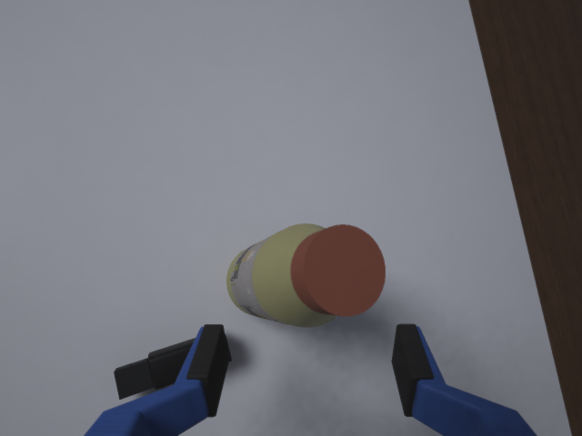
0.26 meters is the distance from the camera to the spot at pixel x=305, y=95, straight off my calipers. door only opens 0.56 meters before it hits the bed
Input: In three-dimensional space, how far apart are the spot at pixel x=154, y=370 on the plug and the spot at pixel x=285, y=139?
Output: 0.15 meters
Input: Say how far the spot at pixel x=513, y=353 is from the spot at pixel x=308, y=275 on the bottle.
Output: 0.24 meters
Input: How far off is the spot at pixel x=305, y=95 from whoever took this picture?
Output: 0.26 meters
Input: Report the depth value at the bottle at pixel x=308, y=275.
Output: 0.12 meters
